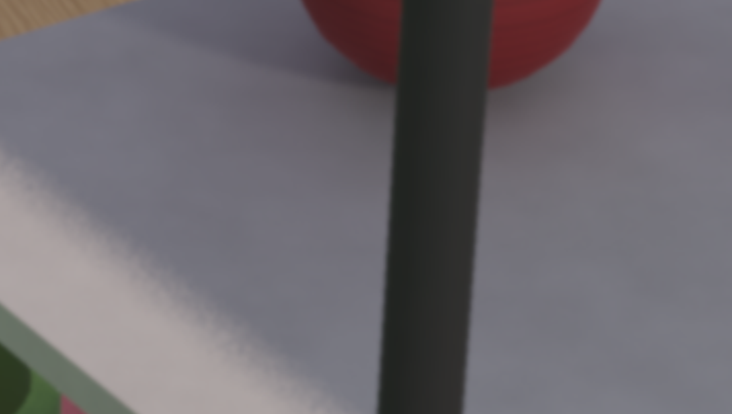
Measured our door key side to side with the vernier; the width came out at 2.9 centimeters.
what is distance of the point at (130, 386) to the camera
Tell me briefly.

The point at (130, 386) is at a depth of 82.8 centimeters.

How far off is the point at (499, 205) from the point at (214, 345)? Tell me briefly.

The point at (214, 345) and the point at (499, 205) are 9.3 centimeters apart.

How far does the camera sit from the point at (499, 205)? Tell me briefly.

Along the camera's viewing axis, the point at (499, 205) is 90.3 centimeters out.

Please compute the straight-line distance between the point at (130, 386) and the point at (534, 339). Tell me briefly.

The point at (130, 386) and the point at (534, 339) are 9.2 centimeters apart.

